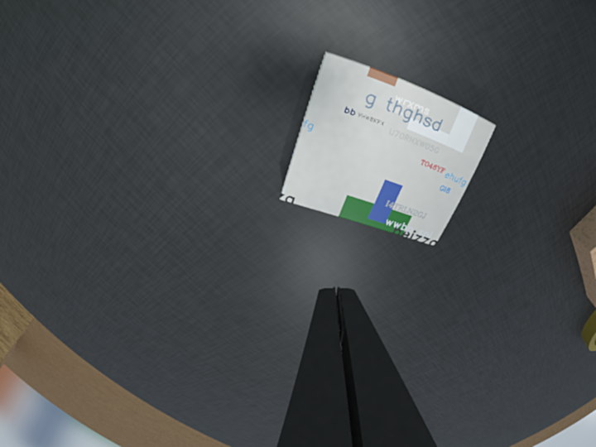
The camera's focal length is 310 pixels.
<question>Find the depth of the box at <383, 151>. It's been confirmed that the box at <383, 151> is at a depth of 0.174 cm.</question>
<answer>It looks closer to 0.174 meters, so I'd double-check that 0.174 cm.</answer>
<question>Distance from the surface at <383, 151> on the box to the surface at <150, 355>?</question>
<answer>0.352 meters</answer>
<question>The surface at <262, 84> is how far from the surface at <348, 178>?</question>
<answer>0.079 meters</answer>
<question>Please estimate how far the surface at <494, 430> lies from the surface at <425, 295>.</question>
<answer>0.491 meters</answer>
